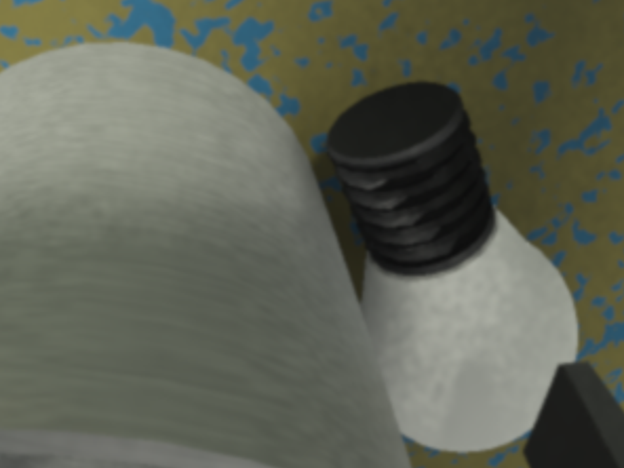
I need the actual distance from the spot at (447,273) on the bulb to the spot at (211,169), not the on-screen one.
50 millimeters.

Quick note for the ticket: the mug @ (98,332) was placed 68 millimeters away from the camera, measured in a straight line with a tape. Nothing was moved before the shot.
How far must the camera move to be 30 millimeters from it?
38 millimeters.

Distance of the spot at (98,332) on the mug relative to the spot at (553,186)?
132 millimeters.

